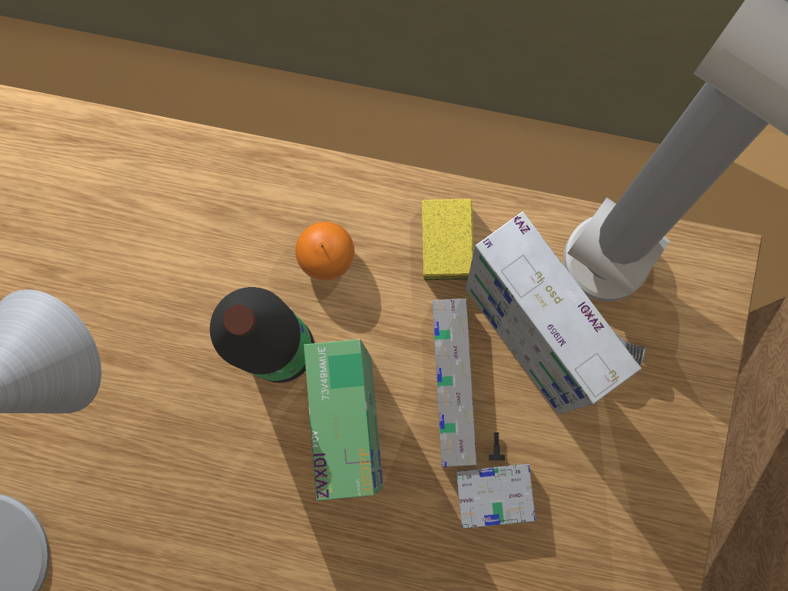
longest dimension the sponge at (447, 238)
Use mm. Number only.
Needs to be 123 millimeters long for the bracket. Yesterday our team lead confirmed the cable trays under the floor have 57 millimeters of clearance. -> 99
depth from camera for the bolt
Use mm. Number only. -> 1386
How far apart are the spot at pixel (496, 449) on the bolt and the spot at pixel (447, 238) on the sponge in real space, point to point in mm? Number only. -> 267
